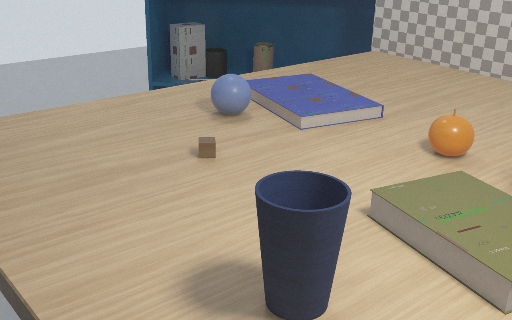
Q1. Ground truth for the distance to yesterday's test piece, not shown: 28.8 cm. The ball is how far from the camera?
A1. About 92.8 cm from the camera.

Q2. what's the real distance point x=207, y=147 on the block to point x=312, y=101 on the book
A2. Just about 26.1 cm.

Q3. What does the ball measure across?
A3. It's about 6.5 cm across.

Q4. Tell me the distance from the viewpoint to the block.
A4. I'd estimate 78.6 cm.

